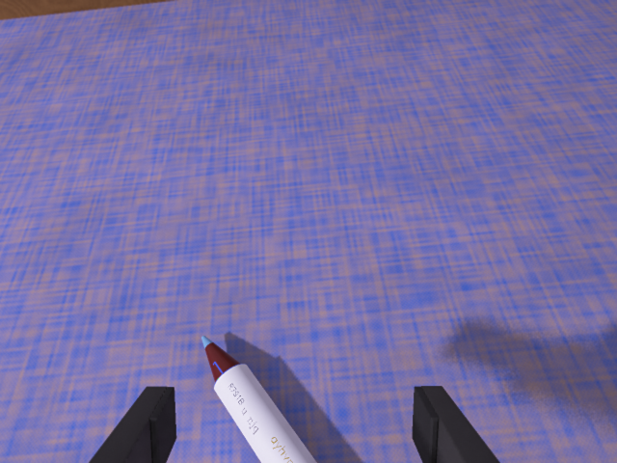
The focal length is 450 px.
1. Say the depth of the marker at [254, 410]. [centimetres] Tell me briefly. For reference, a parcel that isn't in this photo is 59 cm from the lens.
Approximately 19.1 cm.
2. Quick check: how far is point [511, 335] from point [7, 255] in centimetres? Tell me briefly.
~29.2 cm
